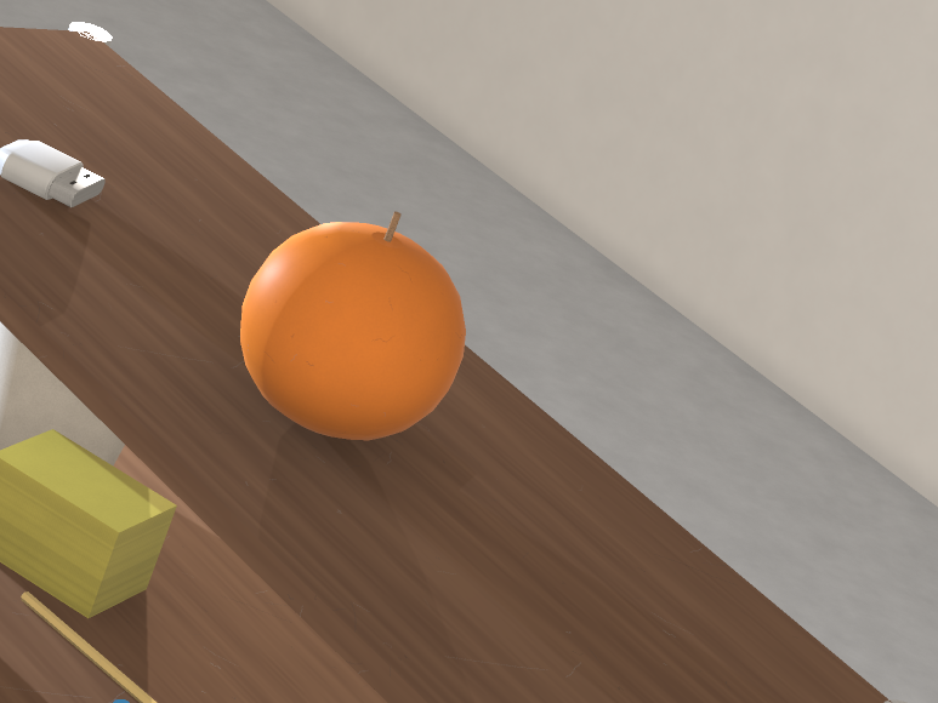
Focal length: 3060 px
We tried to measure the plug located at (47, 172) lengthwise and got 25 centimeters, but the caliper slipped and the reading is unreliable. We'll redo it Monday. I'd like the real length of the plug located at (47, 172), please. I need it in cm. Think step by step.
Depth ≈ 112.9 cm
Edge pixels: (0, 149), (94, 196)
Size in the image = √((94 − 0)² + (196 − 149)²) = 105 px
Actual size = depth × size in the image / focal length = 112.9 × 105 / 3060 = 3.9 cm
